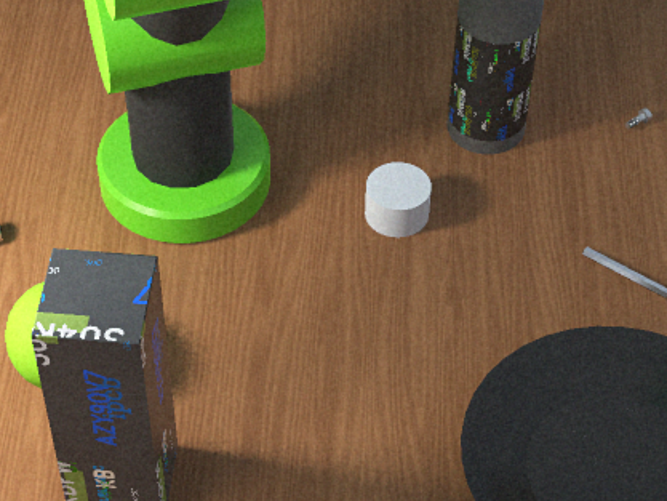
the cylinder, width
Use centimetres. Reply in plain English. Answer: For the cylinder, the width is 5 cm.
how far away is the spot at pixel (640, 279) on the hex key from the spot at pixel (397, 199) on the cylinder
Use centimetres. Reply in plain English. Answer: The segment joining the spot at pixel (397, 199) on the cylinder and the spot at pixel (640, 279) on the hex key has a length of 19 cm.
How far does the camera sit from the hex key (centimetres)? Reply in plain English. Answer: Measured from the camera, the hex key is 125 cm away.
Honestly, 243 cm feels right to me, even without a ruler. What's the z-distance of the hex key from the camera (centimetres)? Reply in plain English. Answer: Along the camera's viewing axis, the hex key is 125 cm out.
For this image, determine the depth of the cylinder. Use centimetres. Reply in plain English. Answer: Seen from the camera, the cylinder lies at a depth of 127 cm.
